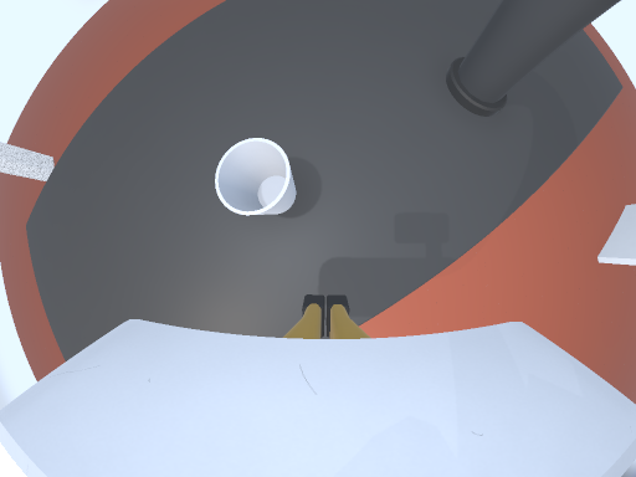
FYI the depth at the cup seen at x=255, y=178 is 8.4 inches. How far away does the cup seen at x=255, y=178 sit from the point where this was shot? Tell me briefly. In camera coordinates, the cup seen at x=255, y=178 has a depth of 8.4 inches.
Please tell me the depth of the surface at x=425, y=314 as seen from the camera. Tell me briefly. The z-distance from the camera to the surface at x=425, y=314 is 35.5 inches.
